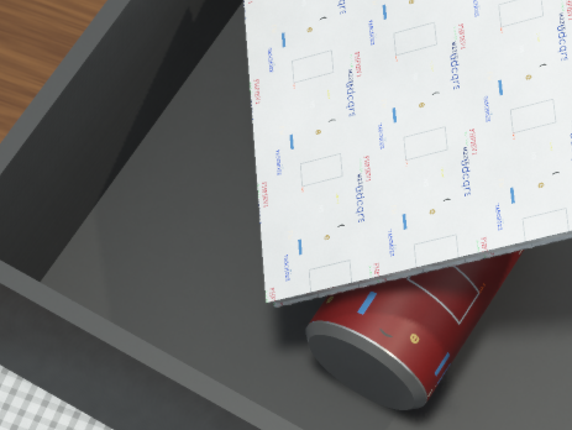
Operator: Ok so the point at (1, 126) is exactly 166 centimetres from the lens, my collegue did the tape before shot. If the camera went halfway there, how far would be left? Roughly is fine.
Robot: 83 centimetres
